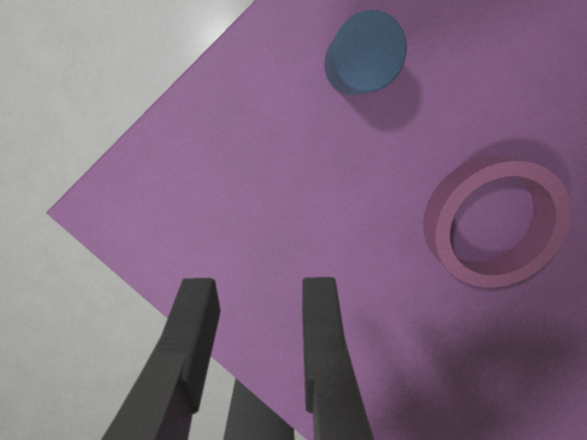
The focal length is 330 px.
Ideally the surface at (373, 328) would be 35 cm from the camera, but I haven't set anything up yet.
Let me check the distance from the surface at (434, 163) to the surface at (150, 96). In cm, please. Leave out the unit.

77.2

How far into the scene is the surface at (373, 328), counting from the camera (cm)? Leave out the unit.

29.5

